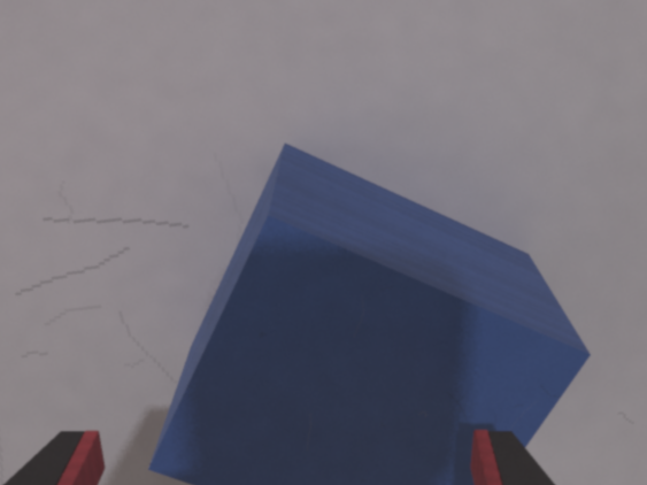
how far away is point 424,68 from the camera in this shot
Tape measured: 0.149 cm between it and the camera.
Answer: That 0.149 cm doesn't fit this picture. I'd estimate 0.149 m.
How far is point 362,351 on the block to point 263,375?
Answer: 0.018 m
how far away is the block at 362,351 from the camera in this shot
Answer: 0.126 m
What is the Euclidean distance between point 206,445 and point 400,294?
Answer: 0.047 m
